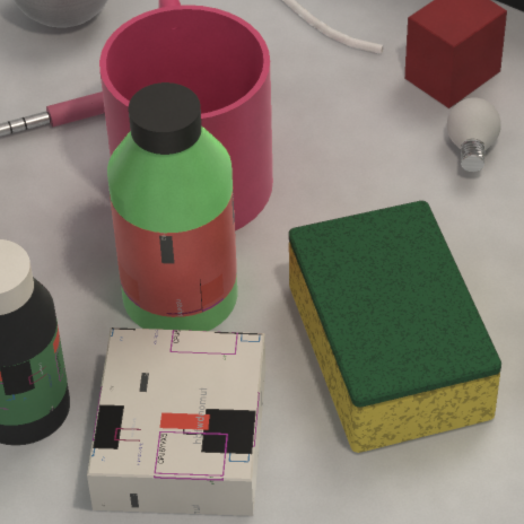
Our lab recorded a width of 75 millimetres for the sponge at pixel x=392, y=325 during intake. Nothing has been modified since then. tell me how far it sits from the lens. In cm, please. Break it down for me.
True size = 7.5 cm (as stated)
Endpoints: (315, 353), (468, 294)
Apparent size = √((468 - 315)² + (353 - 294)²) = 164 px
Focal length ≈ 1810 px
Distance = focal length · true size / apparent size = 1810 · 7.5 / 164 = 82.8 cm
